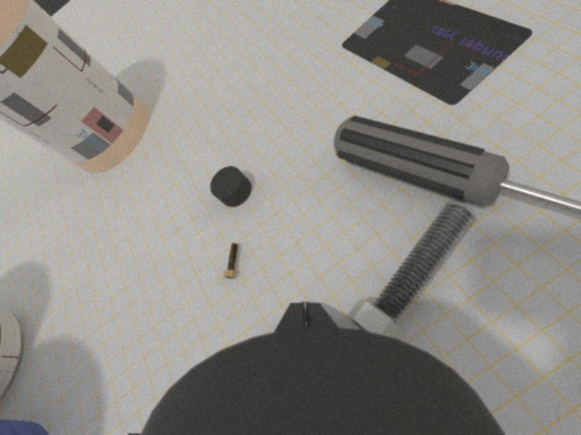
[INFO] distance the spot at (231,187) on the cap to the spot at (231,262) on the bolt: 41 mm
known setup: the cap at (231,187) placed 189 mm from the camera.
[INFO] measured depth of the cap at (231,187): 189 mm
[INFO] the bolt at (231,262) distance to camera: 178 mm
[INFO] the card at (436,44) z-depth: 190 mm
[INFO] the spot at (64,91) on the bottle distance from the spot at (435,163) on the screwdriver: 210 mm
